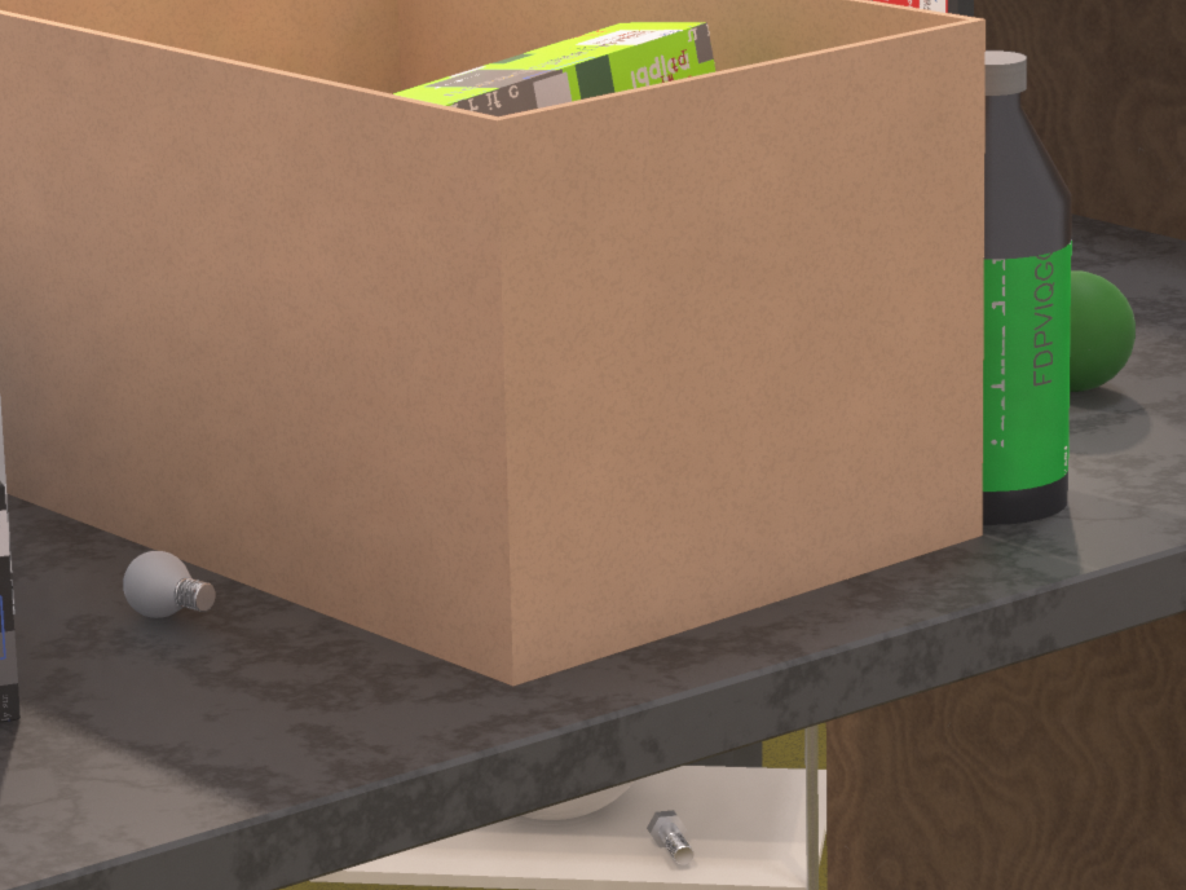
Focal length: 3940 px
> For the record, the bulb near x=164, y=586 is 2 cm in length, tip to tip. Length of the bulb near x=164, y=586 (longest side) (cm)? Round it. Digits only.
2
